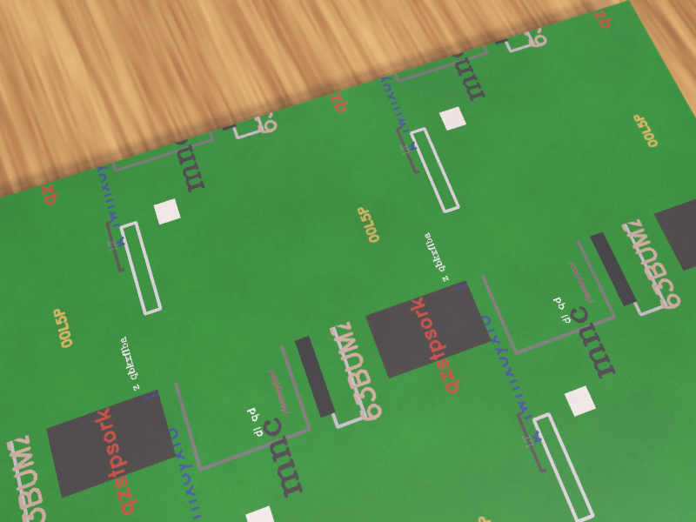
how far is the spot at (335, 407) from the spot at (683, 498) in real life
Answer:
I get 9.5 centimeters.
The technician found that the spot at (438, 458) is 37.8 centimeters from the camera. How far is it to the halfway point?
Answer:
Going by the figure you gave, it's 18.9 centimeters.
